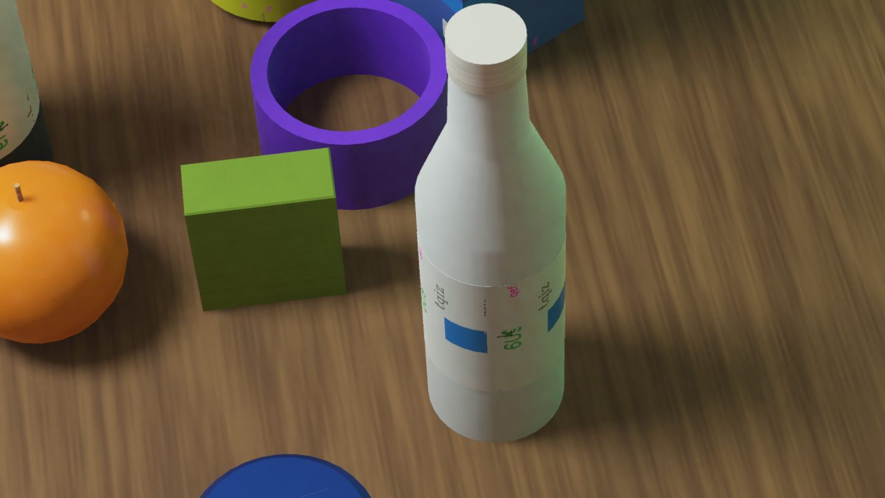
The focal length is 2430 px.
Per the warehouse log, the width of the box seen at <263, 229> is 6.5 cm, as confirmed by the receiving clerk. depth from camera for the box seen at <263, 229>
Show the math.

Real span = 6.5 cm (from the question)
Endpoints: (189, 238), (338, 220)
Apparent span = sqrt((338 - 189)^2 + (238 - 220)^2) = 150 px
Depth = focal length * real span / apparent span = 2430 * 6.5 / 150 = 105.3 cm
